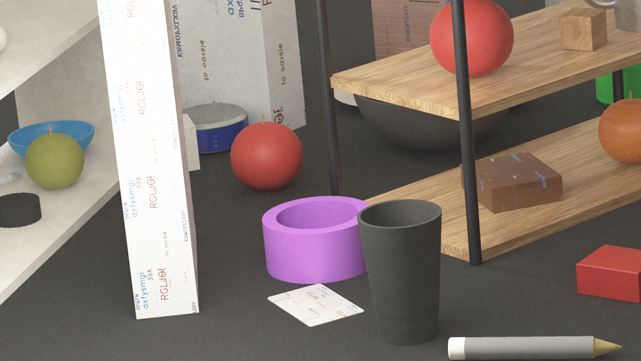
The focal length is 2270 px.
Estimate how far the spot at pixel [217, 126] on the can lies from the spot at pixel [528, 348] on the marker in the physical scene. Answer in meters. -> 0.68
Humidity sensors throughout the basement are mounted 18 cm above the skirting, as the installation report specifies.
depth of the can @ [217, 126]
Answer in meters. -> 2.43
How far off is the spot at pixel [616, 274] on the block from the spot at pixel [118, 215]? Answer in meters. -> 0.57
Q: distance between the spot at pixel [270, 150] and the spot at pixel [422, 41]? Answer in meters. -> 0.42
